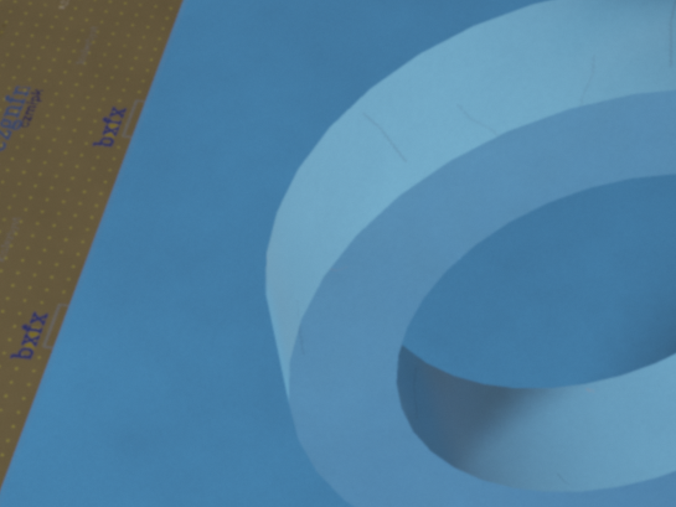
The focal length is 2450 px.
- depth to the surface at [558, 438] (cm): 43.4
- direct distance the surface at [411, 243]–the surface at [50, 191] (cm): 153.7
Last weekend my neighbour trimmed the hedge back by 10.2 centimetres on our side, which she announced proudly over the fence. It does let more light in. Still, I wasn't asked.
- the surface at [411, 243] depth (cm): 37.3
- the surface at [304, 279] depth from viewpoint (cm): 38.2
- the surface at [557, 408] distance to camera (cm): 43.9
